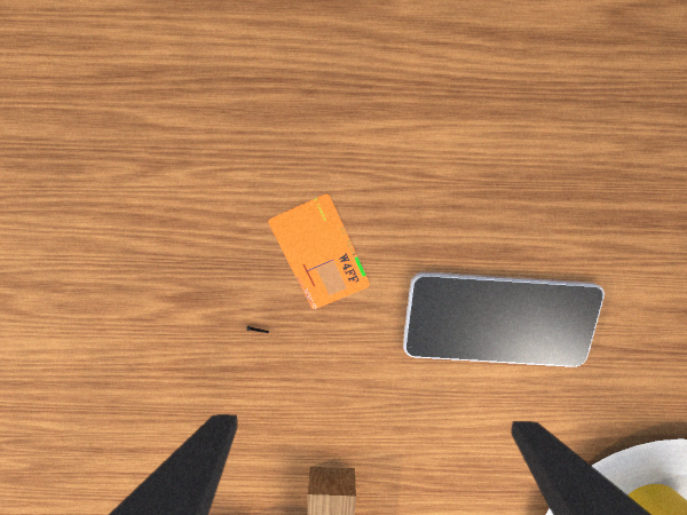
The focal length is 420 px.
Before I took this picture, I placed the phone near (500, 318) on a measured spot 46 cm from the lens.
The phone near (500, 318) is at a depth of 46 cm.
